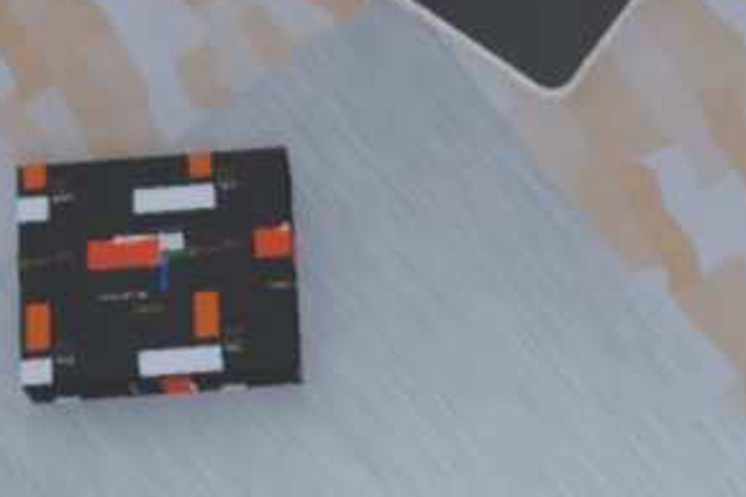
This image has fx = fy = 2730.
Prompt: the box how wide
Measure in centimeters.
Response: Around 9 centimeters, I'd say.

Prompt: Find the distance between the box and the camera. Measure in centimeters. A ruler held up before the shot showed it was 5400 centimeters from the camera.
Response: That 5400 centimeters doesn't fit this picture. I'd estimate 88.8 centimeters.

